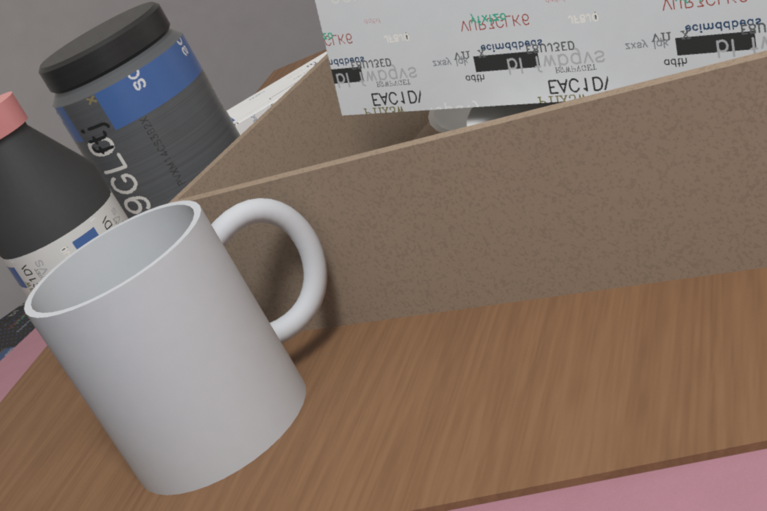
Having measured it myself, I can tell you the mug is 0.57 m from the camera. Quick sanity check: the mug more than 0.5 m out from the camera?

yes

